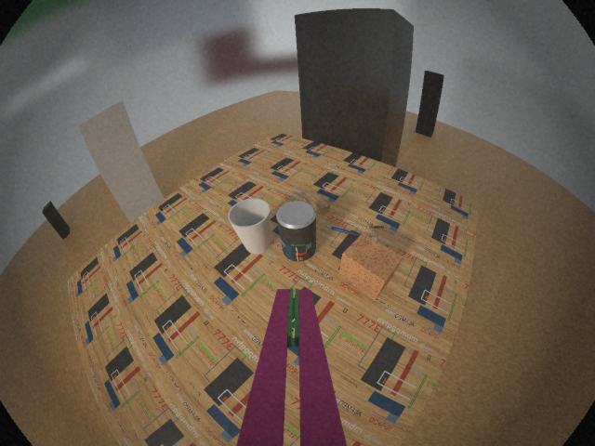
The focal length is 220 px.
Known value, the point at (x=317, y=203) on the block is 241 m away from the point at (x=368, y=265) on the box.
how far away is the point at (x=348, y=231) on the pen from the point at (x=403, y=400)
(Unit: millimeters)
about 375 mm

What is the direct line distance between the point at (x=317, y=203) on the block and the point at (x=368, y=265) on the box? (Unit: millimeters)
That 241 m doesn't fit this picture. I'd estimate 241 mm.

